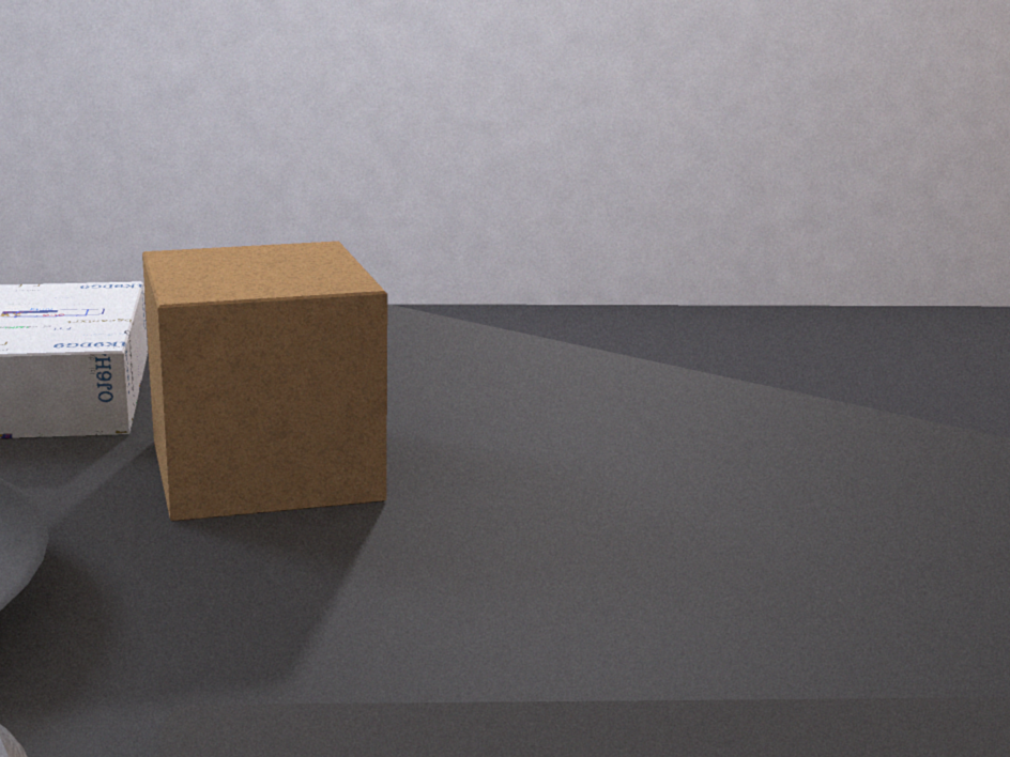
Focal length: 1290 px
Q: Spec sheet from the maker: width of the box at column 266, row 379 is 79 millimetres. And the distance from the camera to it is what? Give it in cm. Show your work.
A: Real size ≈ 7.9 cm (your figure)
Edge pixels: (151, 386), (386, 372)
Size in pixels = √((386 − 151)² + (386 − 372)²) = 235 px
Depth = focal length × real size ÷ size in pixels = 1290 × 7.9 ÷ 235 = 43.4 cm
